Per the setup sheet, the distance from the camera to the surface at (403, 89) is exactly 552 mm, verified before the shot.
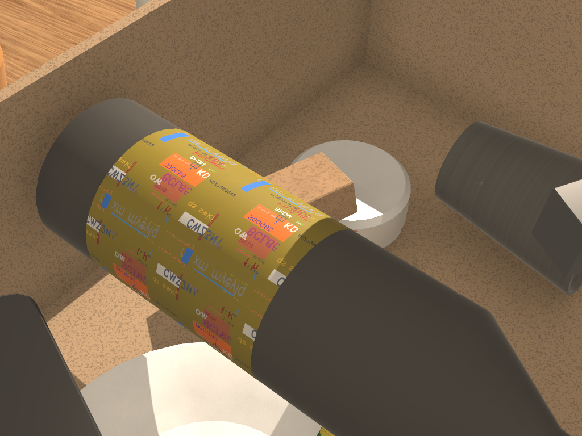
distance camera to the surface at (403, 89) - 552 mm
